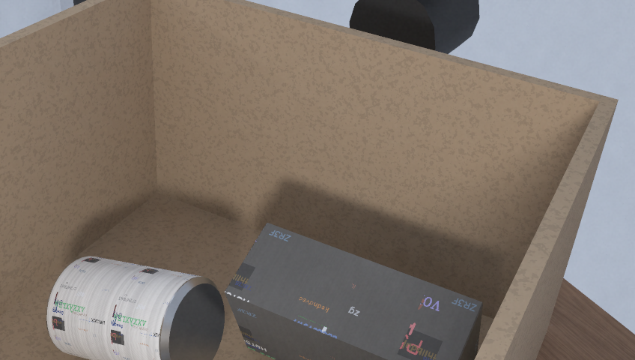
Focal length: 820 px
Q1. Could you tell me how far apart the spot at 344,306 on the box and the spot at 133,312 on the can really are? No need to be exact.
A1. 14cm.

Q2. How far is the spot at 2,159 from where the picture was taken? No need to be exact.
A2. 60cm.

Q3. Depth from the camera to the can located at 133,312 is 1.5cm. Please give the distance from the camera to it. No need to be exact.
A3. Roughly 55cm. The 1.5cm figure must have the wrong number or unit.

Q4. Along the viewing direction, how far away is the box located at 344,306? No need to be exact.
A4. 56cm.

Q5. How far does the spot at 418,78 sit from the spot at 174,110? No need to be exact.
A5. 25cm.

